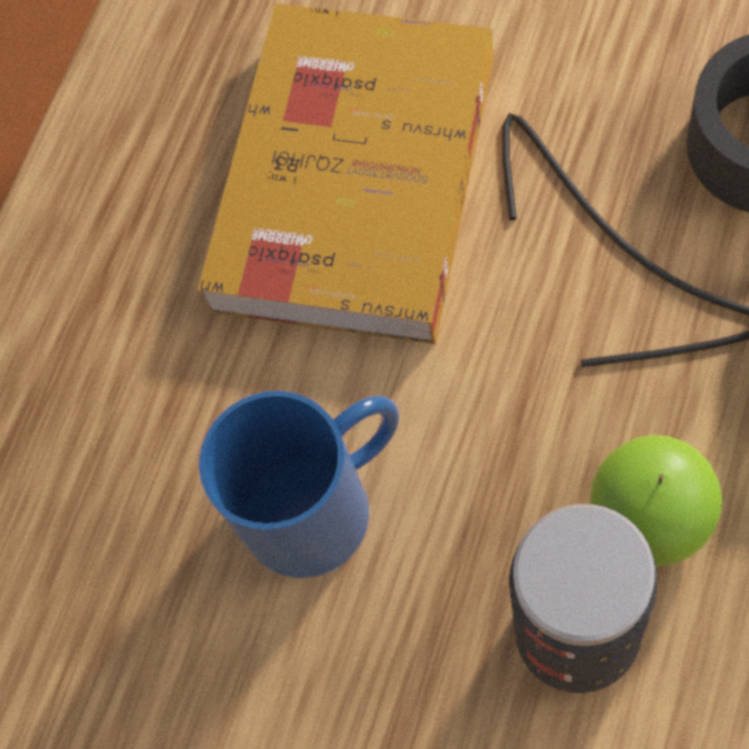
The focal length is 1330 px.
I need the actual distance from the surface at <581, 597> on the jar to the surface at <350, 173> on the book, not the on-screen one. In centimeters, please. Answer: Looks like 33.9 centimetres.
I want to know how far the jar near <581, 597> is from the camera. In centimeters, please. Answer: Around 61.2 centimetres.
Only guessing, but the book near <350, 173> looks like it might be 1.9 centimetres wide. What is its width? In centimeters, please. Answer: I'd put it at 14.8 centimetres.
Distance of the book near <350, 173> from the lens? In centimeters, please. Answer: Roughly 81.8 centimetres from the viewpoint.
